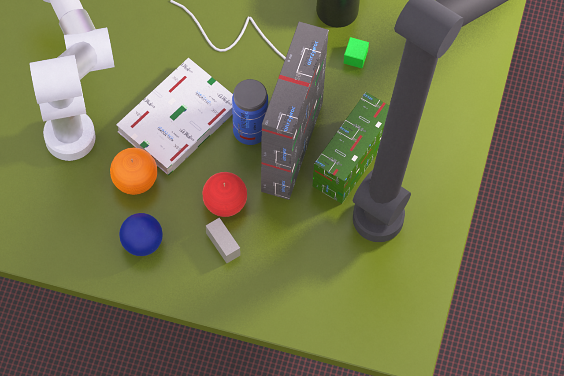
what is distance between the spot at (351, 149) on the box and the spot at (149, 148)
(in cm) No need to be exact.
36
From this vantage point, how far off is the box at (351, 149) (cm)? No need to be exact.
285
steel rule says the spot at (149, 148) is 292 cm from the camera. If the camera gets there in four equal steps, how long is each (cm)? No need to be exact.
73
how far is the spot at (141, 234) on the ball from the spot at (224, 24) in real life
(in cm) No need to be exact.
48
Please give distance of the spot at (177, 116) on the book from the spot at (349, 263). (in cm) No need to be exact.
41
